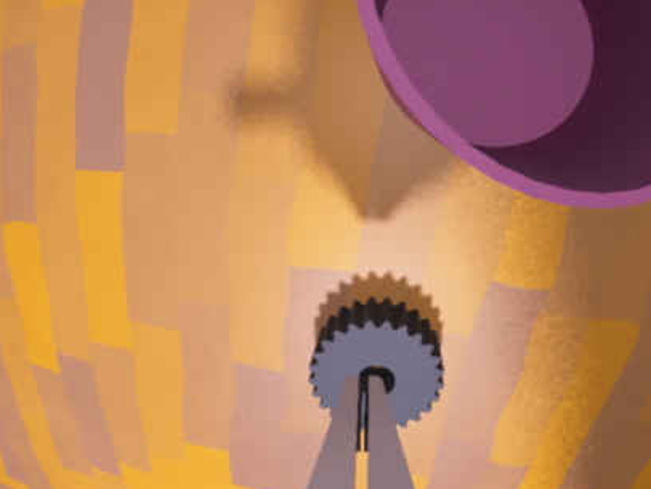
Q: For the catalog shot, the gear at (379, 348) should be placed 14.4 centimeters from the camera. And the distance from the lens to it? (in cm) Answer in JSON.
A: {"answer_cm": 16.9}
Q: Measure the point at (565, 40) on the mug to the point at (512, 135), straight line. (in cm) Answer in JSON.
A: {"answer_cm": 4.4}
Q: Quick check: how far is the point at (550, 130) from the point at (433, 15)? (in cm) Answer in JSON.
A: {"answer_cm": 6.2}
